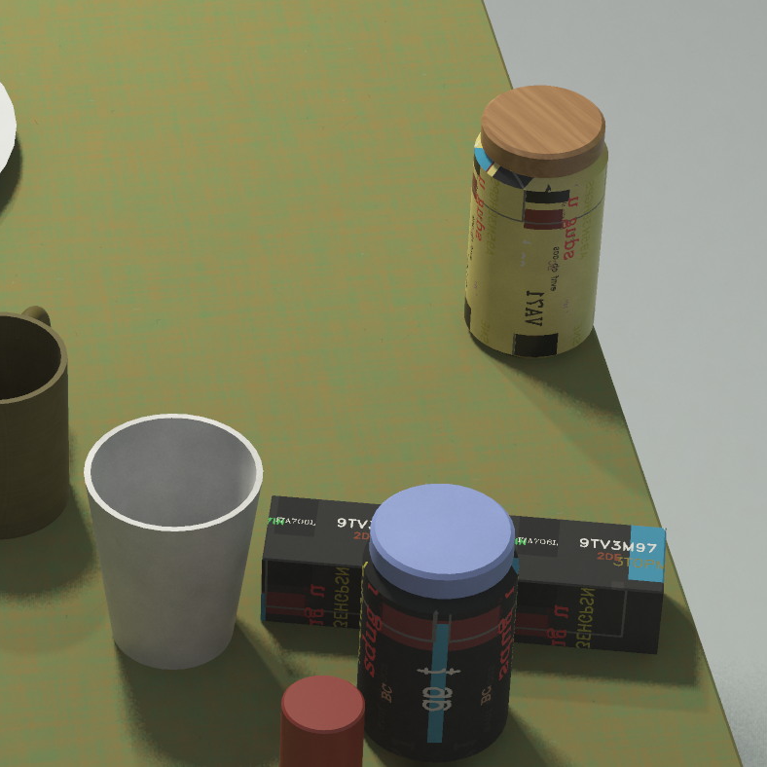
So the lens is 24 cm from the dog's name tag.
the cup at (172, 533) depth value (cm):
192
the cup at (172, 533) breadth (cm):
7
